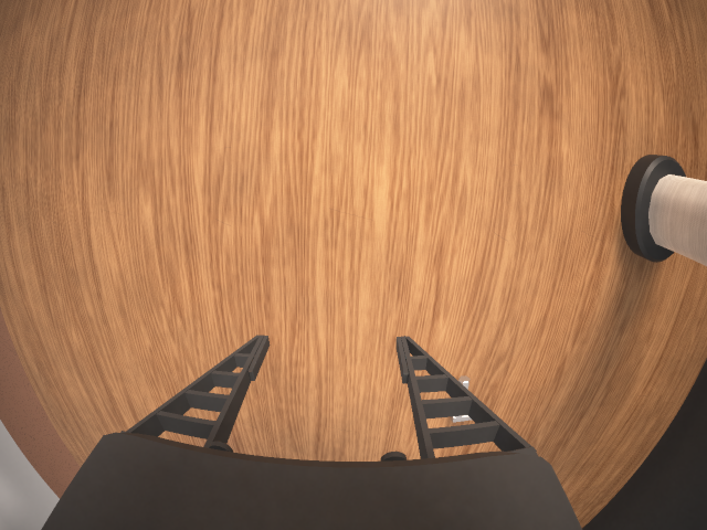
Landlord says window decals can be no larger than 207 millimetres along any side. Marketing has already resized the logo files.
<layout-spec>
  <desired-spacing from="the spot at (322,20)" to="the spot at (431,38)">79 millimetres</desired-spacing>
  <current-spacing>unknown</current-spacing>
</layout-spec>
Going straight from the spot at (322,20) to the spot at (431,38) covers 68 millimetres.
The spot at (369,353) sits 223 millimetres from the camera.
